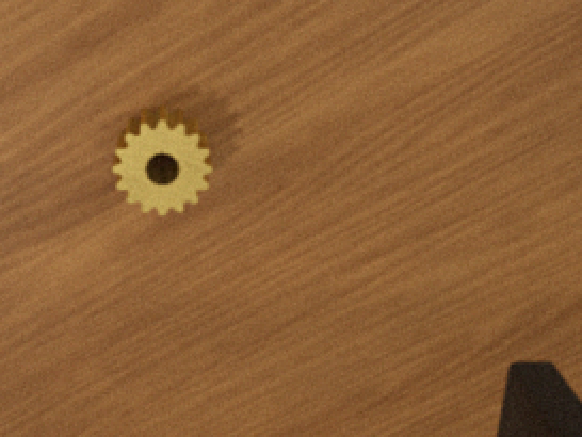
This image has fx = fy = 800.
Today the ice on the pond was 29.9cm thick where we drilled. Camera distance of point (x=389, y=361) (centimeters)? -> 30.2cm
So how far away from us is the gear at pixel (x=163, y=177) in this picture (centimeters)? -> 25cm
